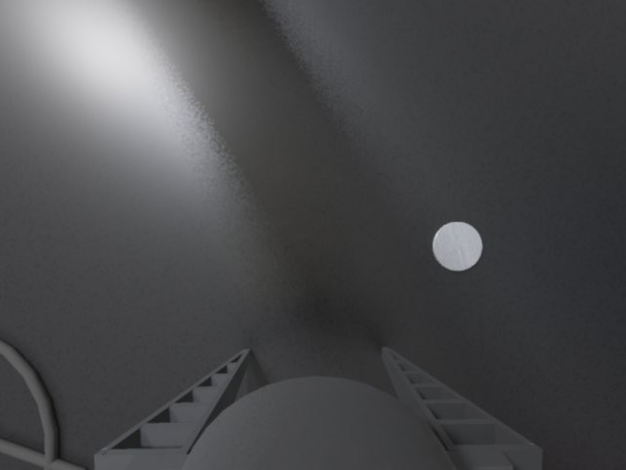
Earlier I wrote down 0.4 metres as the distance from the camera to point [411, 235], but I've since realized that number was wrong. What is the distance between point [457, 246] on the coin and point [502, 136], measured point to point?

Around 0.062 metres, point to point.

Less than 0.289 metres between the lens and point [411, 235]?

yes

